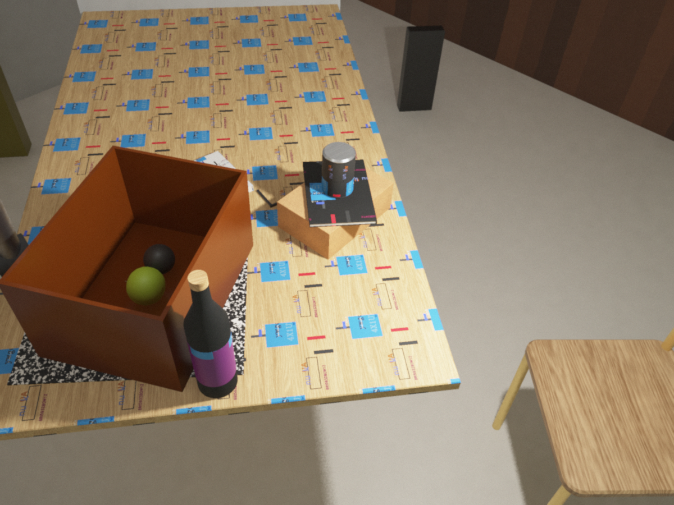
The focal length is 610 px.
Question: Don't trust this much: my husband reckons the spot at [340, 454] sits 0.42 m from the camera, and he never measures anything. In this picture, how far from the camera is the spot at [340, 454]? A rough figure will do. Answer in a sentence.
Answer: The z-distance from the camera to the spot at [340, 454] is 1.96 m.

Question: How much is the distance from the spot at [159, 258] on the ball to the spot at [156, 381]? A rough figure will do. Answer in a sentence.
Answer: The distance from the spot at [159, 258] on the ball to the spot at [156, 381] is 0.28 m.

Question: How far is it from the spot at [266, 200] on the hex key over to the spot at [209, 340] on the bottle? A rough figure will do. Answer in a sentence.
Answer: As the crow flies, the spot at [266, 200] on the hex key to the spot at [209, 340] on the bottle is 0.58 m.

